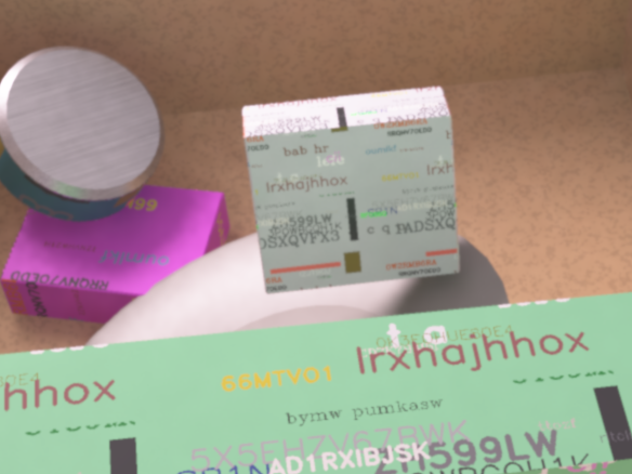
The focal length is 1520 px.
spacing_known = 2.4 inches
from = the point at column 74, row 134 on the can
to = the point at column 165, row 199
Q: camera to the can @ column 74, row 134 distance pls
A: 29.6 inches
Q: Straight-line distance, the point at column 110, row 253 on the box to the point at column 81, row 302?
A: 1.1 inches
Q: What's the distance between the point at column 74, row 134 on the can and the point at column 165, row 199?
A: 2.4 inches
